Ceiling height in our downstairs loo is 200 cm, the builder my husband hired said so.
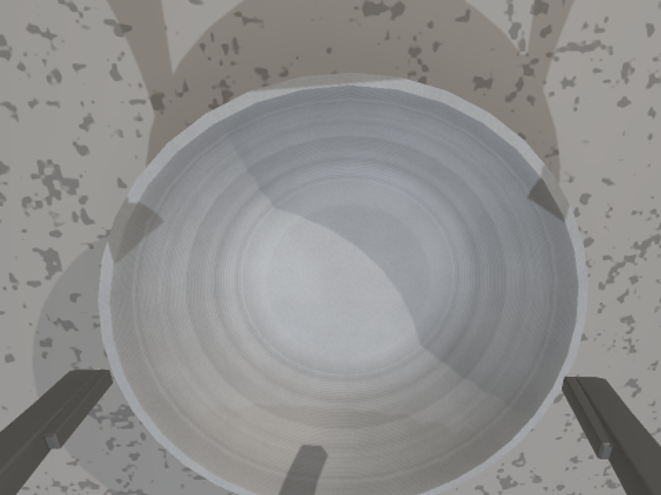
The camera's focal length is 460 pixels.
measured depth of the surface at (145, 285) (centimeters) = 14.4
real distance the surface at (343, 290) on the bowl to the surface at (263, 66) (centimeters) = 8.2
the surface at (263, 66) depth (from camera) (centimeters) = 15
